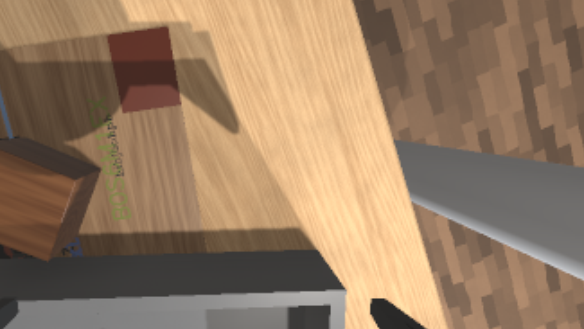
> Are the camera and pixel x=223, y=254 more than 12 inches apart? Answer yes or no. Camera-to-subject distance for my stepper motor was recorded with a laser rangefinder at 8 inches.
No.
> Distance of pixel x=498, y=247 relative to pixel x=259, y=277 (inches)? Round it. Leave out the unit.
43
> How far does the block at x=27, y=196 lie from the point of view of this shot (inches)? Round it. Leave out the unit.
7
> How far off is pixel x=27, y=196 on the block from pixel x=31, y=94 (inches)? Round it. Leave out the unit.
3
